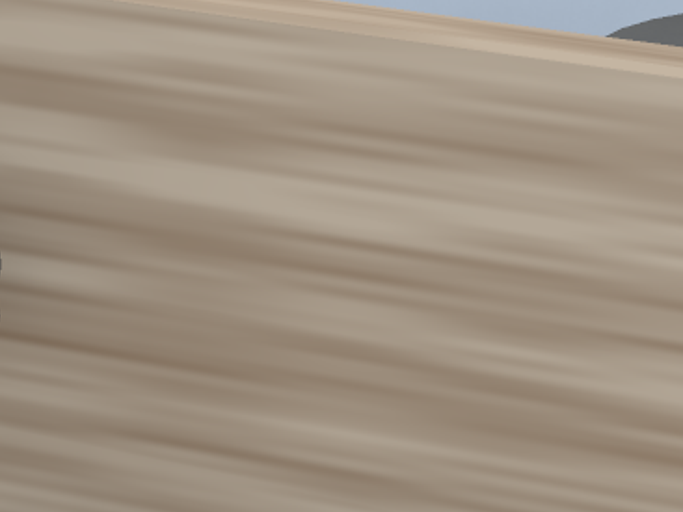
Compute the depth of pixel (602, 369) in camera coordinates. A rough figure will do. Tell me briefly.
The camera is 0.45 m from pixel (602, 369).
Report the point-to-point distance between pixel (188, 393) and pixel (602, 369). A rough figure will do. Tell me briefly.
Roughly 0.05 m in a straight line.
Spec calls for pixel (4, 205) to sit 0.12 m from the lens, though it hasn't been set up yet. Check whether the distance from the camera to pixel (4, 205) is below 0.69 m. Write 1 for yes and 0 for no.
1
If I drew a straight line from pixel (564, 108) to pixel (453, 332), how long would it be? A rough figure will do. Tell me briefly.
approx 0.03 m
